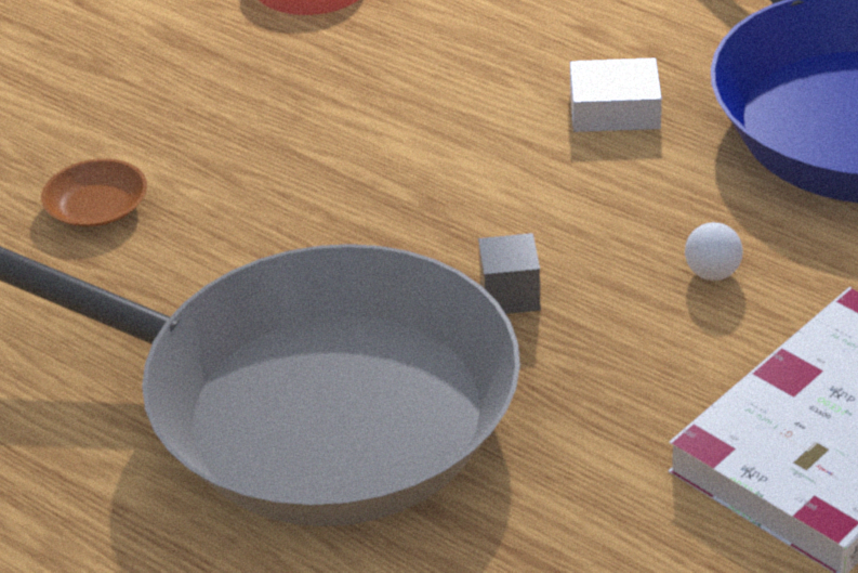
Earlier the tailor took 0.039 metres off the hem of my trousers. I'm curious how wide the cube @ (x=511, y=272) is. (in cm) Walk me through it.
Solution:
Distance from the camera ≈ 139.1 cm
Edges: (481, 277), (539, 271)
Apparent size = √((539 - 481)² + (277 - 271)²) = 58 px
Focal length ≈ 2060 px
True size = distance from the camera · apparent size / focal length = 139.1 · 58 / 2060 = 3.9 cm
